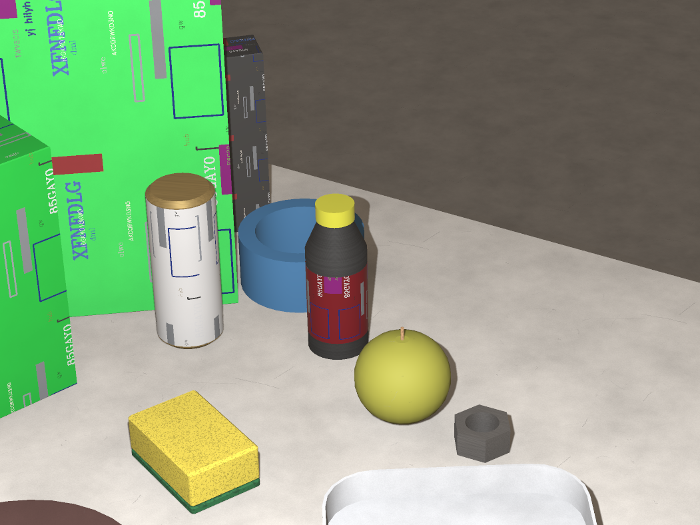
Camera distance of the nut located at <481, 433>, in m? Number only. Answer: 1.37
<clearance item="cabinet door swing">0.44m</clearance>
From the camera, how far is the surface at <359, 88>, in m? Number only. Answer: 3.63
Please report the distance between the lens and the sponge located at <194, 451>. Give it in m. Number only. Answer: 1.33
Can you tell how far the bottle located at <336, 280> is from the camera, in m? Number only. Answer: 1.45
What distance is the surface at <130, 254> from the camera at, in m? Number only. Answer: 1.52
